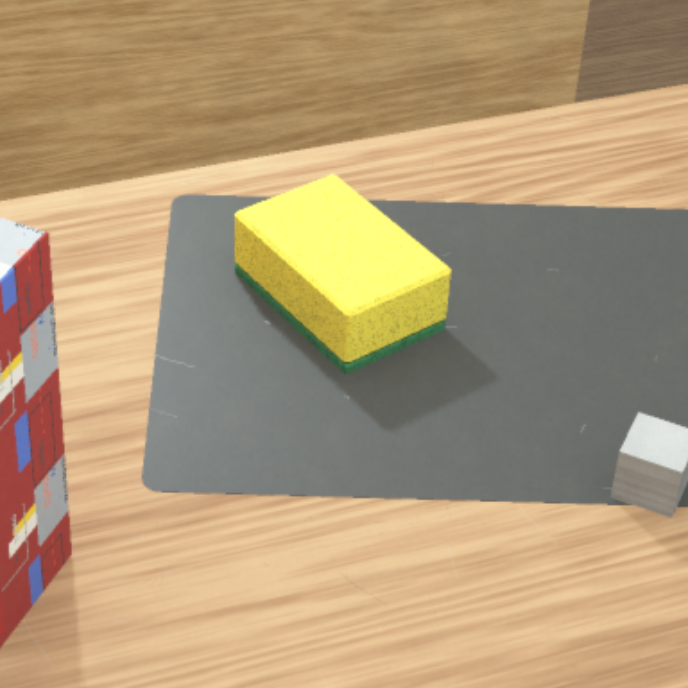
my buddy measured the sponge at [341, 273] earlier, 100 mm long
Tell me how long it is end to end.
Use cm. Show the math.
Physical size ≈ 10.0 cm (from the question)
No estimate is needed, so the answer is 10.0 cm.
